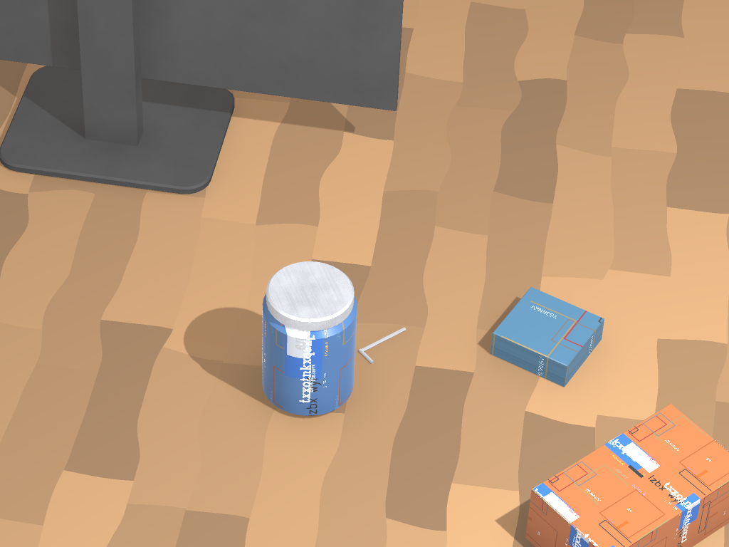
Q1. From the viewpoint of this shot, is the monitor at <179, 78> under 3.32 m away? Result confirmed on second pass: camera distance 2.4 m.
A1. yes

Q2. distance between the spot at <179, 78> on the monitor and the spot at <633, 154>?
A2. roughly 0.49 m

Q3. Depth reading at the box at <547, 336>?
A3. roughly 2.22 m

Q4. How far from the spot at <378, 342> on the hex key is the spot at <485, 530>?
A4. roughly 0.25 m

